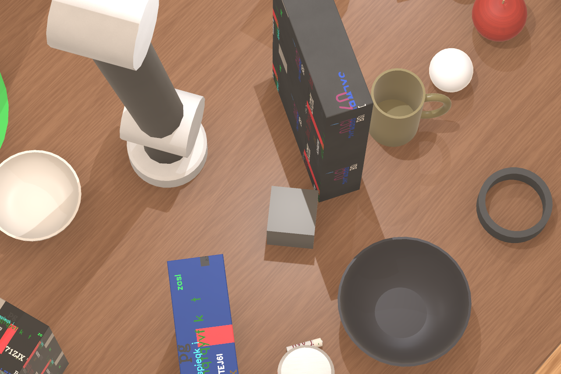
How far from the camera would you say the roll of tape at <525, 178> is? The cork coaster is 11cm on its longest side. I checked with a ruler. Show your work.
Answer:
True size: about 9.2 cm
Edge pixels: (480, 188), (547, 221)
Size in pixels = sqrt((547 - 480)^2 + (221 - 188)^2) = 75 px
Focal length: about 1650 px
Distance = focal length * true size / size in pixels = 1650 * 9.2 / 75 = 202.4 cm
